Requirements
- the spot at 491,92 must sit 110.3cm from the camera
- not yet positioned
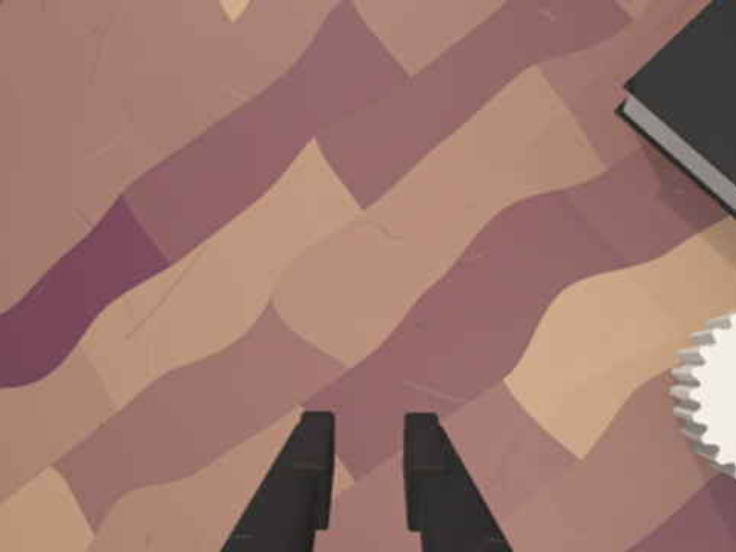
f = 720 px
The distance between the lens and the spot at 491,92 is 21.5cm.
